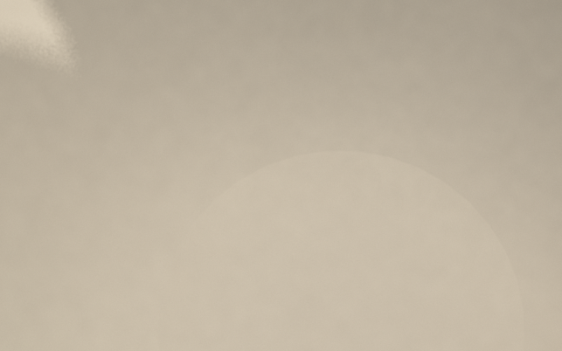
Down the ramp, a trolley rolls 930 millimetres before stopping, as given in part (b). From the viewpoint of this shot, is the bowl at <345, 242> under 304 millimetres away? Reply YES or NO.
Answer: NO
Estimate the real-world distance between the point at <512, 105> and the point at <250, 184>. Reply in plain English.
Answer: Around 50 millimetres, point to point.
